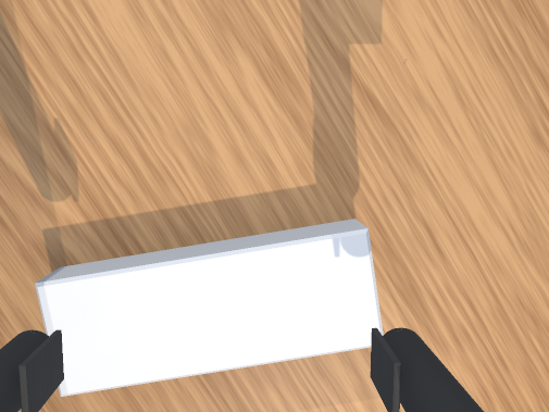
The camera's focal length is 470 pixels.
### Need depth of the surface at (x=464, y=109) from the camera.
about 19.4 cm

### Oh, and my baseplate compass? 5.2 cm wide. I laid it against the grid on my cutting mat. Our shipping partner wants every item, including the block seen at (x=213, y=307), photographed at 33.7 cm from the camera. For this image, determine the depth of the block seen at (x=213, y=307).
about 17.4 cm

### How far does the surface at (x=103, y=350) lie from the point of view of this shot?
about 17.4 cm

